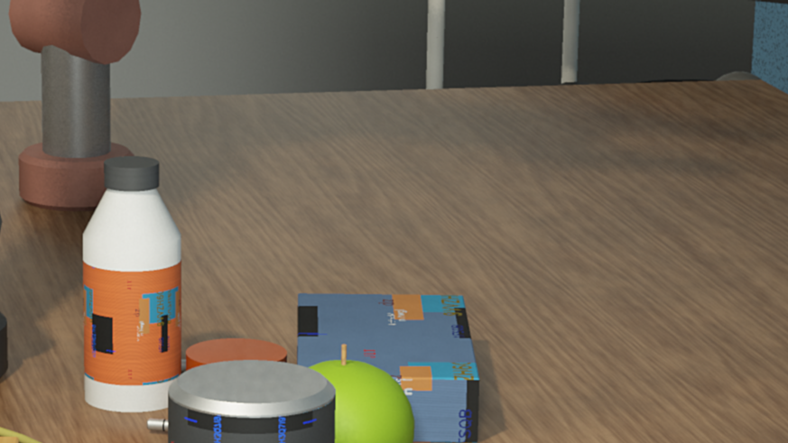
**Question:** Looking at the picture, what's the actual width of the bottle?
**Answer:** Approximately 5 centimeters

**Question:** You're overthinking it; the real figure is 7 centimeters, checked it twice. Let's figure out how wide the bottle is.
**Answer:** 7 centimeters

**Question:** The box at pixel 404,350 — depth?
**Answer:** Approximately 213 centimeters

